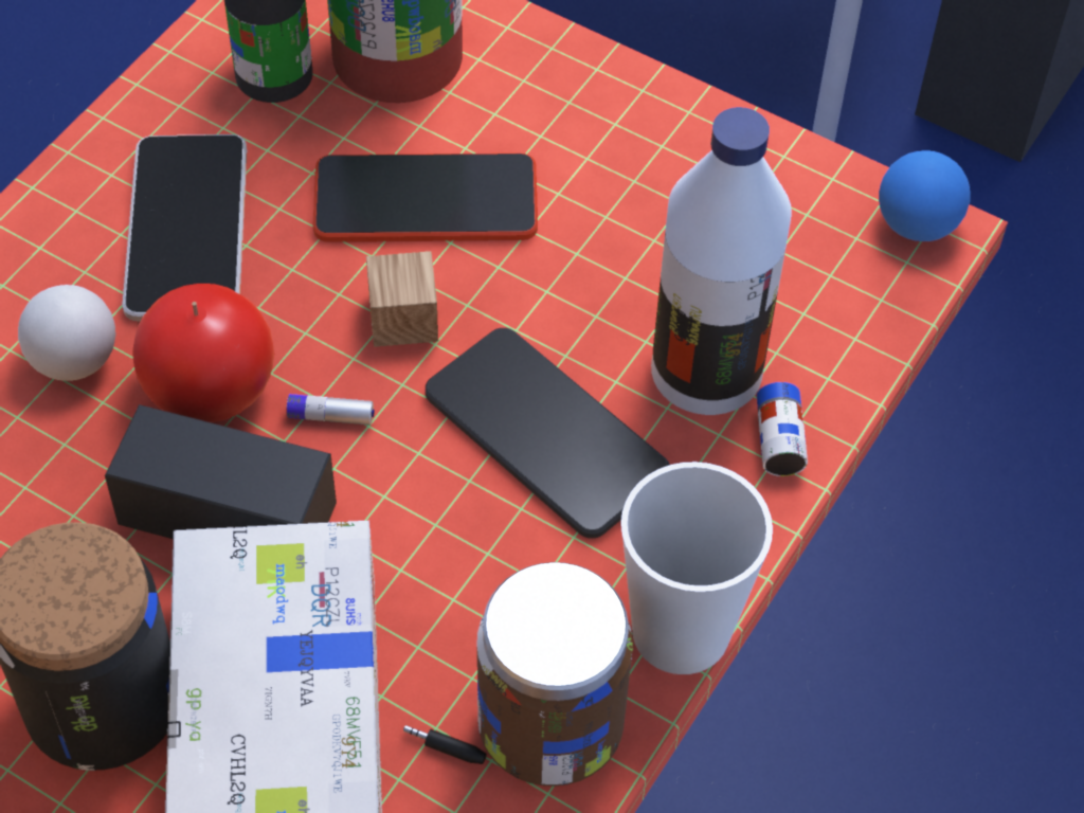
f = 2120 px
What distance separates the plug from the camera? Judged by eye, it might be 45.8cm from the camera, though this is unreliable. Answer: 113.3cm
